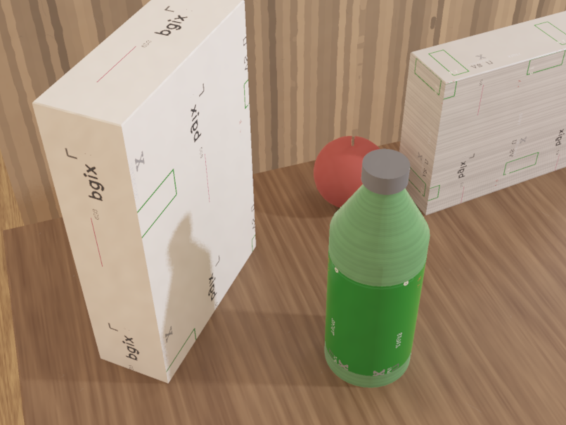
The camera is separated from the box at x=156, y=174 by 0.491 m.
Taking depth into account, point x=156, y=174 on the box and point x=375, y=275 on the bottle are 0.156 m apart.
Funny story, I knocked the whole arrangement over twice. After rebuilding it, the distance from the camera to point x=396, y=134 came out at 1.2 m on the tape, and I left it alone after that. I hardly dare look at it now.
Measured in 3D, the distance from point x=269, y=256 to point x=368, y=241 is 0.204 m.
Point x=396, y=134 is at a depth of 1.2 m.
